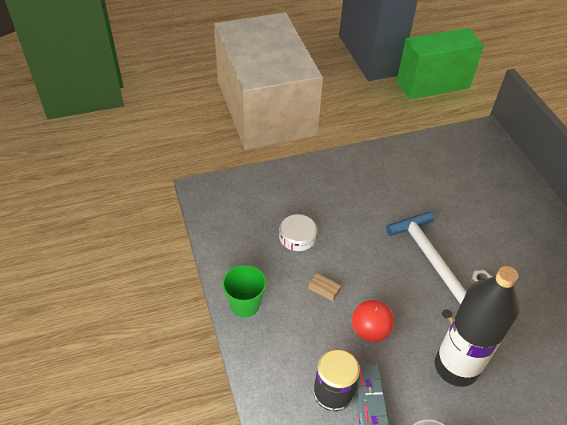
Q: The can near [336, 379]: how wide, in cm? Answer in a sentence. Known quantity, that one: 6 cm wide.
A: You said it's 6 centimetres.
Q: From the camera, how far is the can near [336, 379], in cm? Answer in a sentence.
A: That's 89.6 centimetres.
